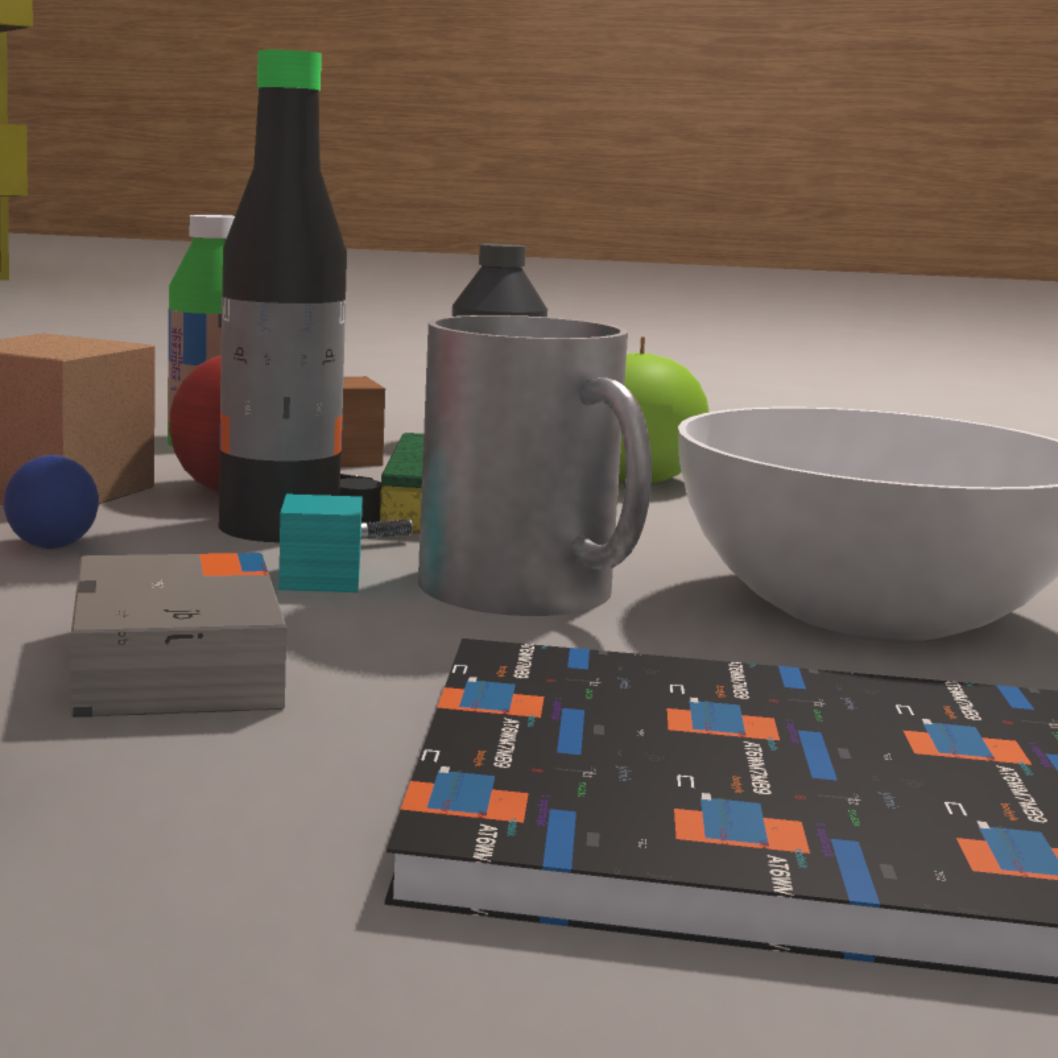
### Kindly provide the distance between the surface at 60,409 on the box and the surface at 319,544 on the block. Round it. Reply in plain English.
A straight line from the surface at 60,409 on the box to the surface at 319,544 on the block would be 18 centimetres long.

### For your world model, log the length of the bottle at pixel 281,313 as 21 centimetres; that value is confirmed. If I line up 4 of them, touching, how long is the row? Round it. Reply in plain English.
That would be 84 centimetres.

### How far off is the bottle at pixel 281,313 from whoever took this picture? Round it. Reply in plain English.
The bottle at pixel 281,313 has a depth from the camera of 59 centimetres.

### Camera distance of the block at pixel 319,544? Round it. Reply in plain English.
Relative to the camera, the block at pixel 319,544 sits at a depth of 54 centimetres.

